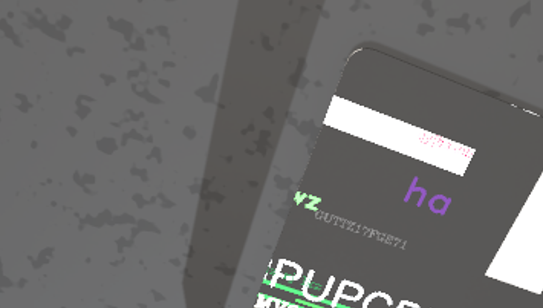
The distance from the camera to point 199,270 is 11.3 cm.
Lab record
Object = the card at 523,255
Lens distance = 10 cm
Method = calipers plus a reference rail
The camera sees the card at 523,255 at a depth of 10 cm.
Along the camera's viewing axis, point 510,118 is 9.1 cm out.
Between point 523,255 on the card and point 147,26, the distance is 6.9 cm.
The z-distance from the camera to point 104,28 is 9.8 cm.
